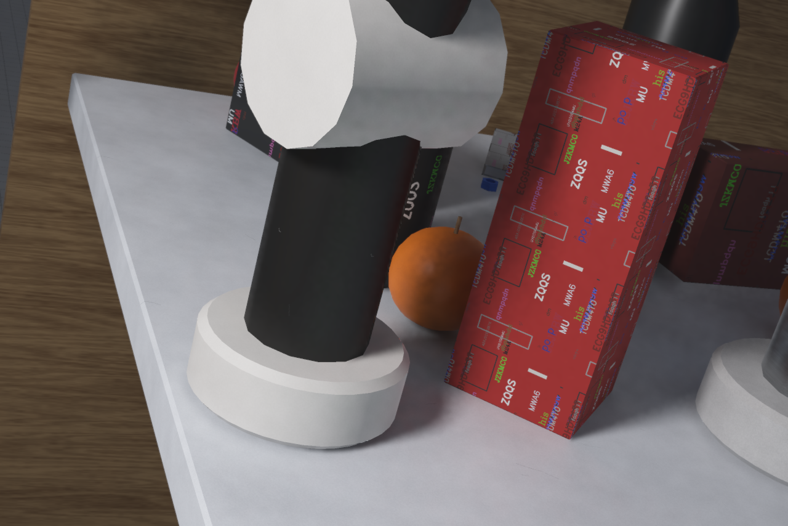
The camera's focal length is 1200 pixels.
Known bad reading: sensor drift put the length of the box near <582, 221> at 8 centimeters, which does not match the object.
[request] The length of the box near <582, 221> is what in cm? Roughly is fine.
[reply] 20
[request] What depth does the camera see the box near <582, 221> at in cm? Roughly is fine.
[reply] 58
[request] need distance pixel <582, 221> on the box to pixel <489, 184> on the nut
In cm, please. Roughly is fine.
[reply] 39
